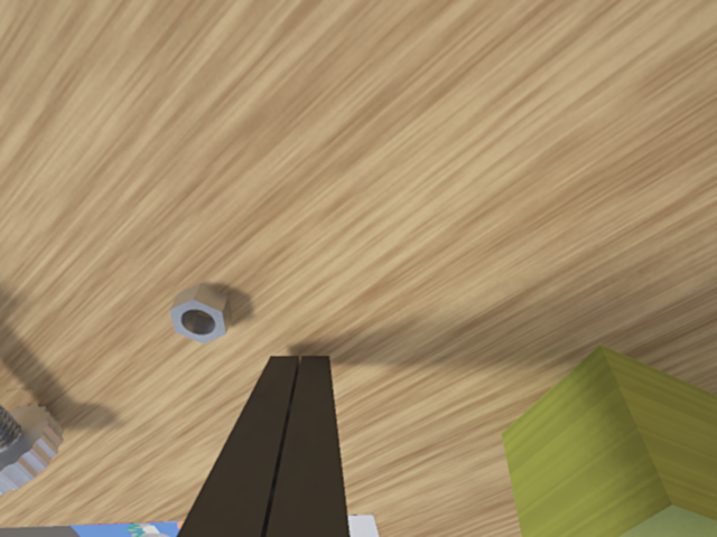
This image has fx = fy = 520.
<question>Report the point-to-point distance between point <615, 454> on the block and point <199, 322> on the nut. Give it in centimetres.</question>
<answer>7.8 cm</answer>
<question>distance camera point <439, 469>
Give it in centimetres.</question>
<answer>12.9 cm</answer>
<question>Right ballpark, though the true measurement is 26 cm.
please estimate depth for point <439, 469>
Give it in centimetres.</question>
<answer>26 cm</answer>
